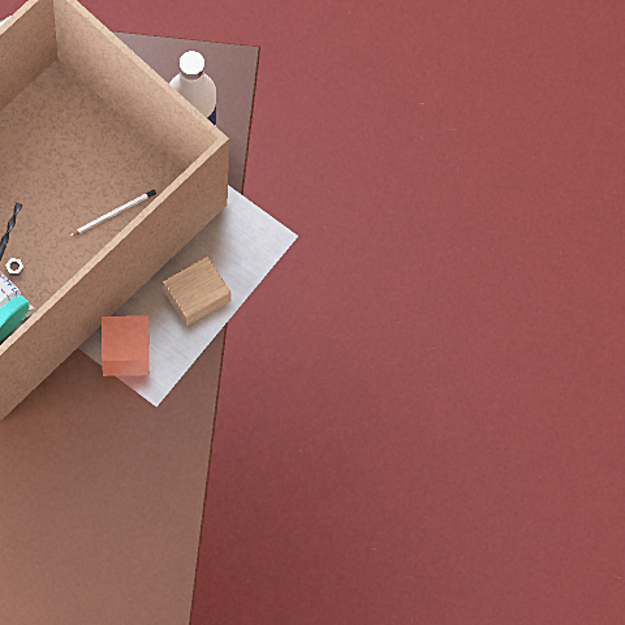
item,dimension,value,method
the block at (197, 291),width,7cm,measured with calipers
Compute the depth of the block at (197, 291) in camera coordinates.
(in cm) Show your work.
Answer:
True size ≈ 7.0 cm (your figure)
Edge pixels: (173, 304), (220, 277)
Size in the image = √((220 - 173)² + (304 - 277)²) = 54 px
Focal length ≈ 4010 px
Depth = focal length · true size / size in the image = 4010 · 7.0 / 54 = 519.8 cm
